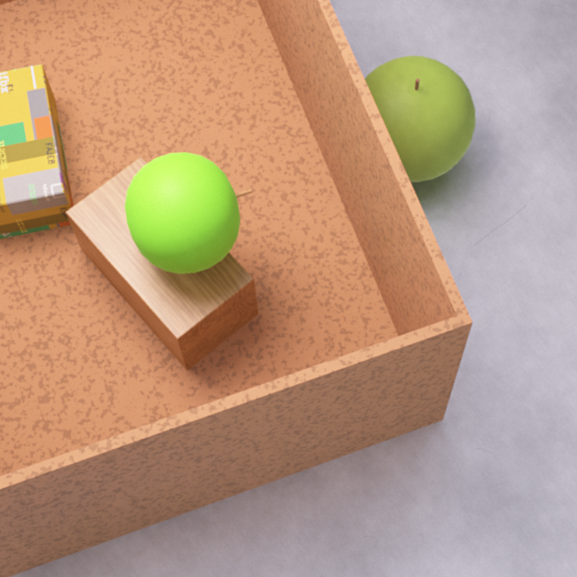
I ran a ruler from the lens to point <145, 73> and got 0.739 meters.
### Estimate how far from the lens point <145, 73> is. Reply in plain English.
Point <145, 73> sits 0.739 meters from the camera.

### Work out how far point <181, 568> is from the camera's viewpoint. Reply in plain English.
Seen from the camera, point <181, 568> lies at a depth of 0.632 meters.

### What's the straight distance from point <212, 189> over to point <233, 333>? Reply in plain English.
Point <212, 189> and point <233, 333> are 0.105 meters apart.

